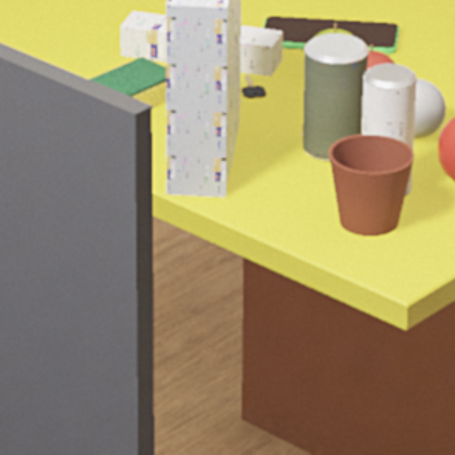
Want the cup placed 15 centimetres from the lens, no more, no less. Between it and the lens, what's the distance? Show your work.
True size ≈ 7.0 cm
Opposite edges: (335, 185), (406, 185)
Size in the image = 406 - 335 = 71 px
Focal length ≈ 2540 px
Depth = focal length × true size / size in the image = 2540 × 7.0 / 71 = 250.4 cm
